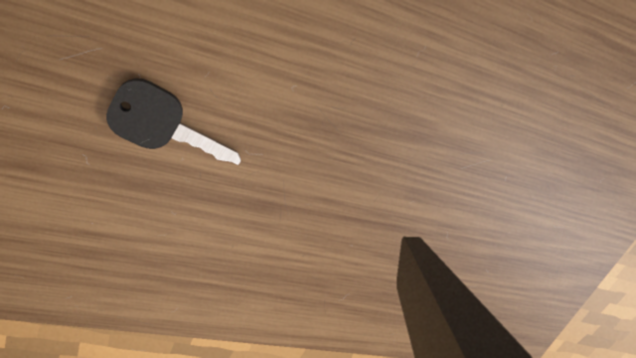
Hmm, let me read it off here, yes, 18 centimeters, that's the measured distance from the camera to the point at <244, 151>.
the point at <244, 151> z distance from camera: 18 centimeters.
